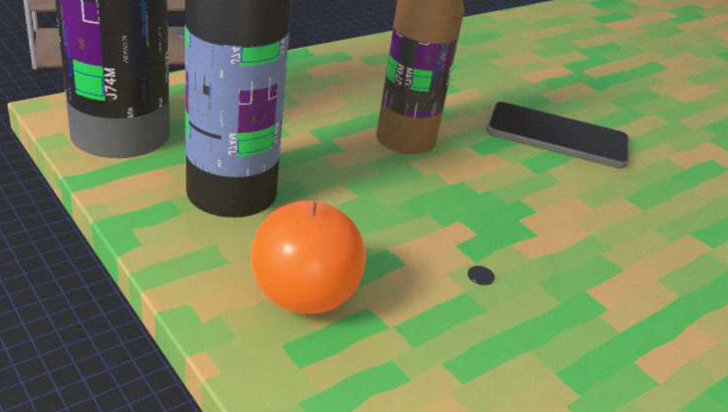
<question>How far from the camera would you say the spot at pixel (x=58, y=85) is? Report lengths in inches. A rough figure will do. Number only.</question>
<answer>86</answer>
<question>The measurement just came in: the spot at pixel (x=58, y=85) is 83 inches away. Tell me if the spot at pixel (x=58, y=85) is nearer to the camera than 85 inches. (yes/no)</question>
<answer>Yes.</answer>
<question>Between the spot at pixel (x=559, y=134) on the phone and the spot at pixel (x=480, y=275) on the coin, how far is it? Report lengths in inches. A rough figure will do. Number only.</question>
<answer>10</answer>
